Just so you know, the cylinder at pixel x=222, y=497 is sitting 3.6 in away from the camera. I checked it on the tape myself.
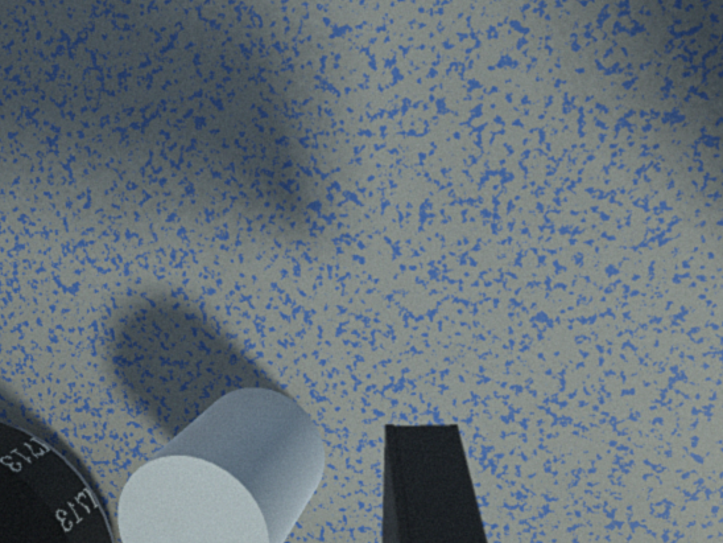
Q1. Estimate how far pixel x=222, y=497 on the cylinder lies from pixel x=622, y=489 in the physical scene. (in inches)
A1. approximately 2.2 in

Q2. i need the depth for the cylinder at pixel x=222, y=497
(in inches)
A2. 3.6 in

